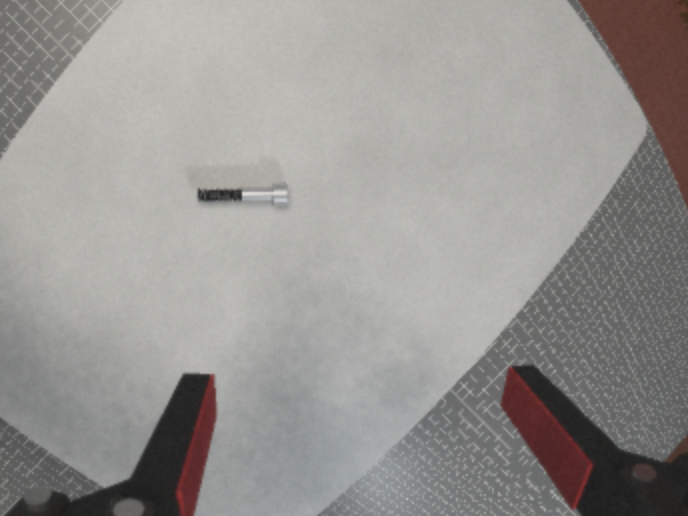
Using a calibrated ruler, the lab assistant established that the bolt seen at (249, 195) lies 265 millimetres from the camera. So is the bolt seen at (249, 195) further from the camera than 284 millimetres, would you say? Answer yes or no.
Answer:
No
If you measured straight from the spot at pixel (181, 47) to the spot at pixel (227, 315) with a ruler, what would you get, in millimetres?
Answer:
163 millimetres
